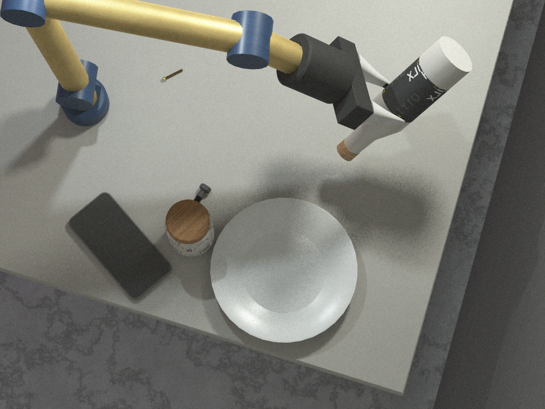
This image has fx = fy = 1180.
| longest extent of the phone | 0.5 ft |
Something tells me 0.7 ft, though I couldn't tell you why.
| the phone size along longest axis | 0.5 ft |
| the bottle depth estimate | 5.2 ft |
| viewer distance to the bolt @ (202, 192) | 5.7 ft |
